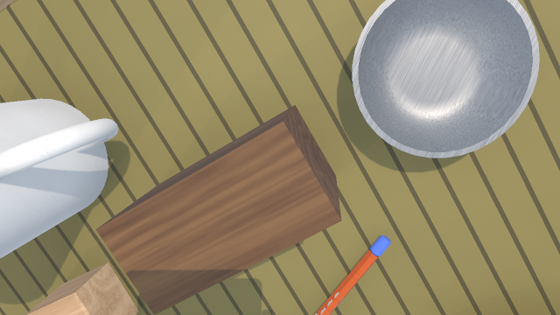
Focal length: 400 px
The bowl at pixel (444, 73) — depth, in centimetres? Roughly 22 centimetres.
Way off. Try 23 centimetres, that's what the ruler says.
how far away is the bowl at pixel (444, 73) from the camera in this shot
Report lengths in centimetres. 23 centimetres.
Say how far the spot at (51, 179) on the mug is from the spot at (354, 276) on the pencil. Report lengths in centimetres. Roughly 19 centimetres.
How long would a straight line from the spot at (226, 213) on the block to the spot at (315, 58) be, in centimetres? Roughly 11 centimetres.
